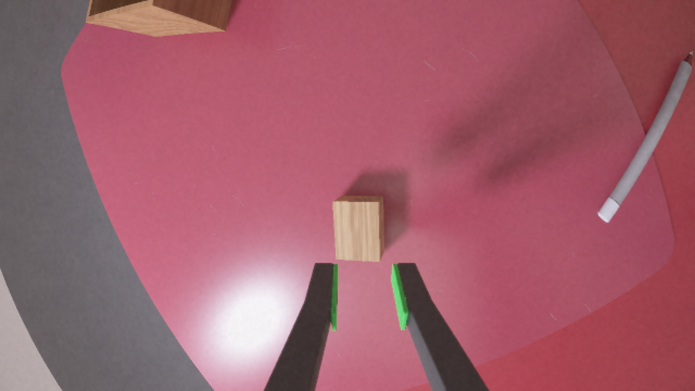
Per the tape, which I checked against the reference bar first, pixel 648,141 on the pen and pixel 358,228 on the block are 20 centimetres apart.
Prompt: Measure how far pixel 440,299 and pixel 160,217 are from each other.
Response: approximately 24.8 centimetres

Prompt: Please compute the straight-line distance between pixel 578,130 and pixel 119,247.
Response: approximately 192.9 centimetres

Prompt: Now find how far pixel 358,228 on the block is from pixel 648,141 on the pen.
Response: 20 centimetres

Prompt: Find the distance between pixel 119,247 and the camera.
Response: approximately 148.9 centimetres

